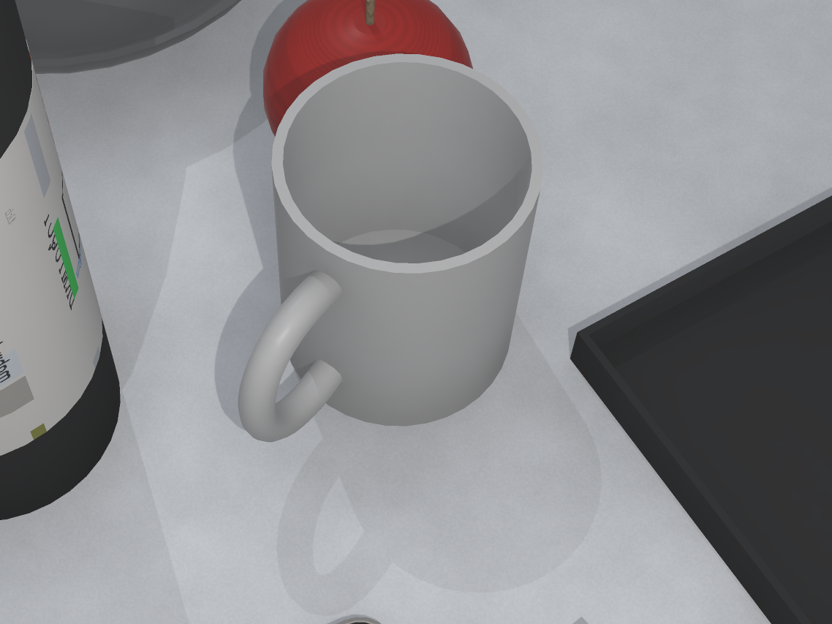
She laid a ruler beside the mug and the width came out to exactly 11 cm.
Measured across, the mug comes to 11 cm.
